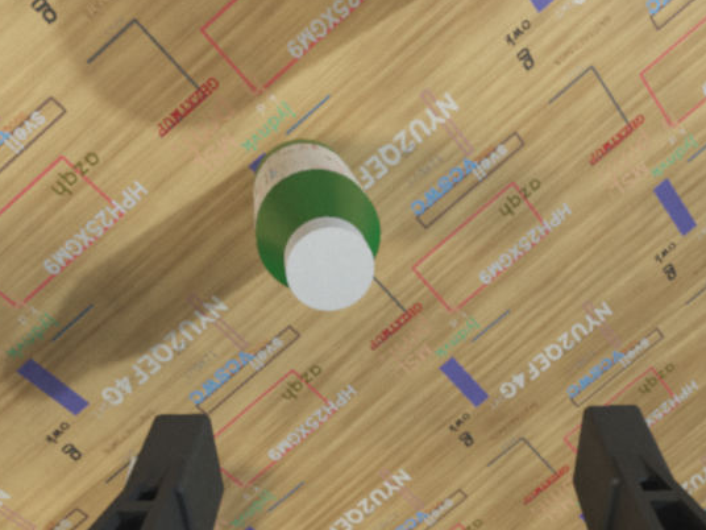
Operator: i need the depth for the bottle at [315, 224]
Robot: 23 cm
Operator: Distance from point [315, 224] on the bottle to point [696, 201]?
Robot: 26.3 cm
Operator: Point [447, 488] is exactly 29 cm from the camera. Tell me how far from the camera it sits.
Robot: 29 cm
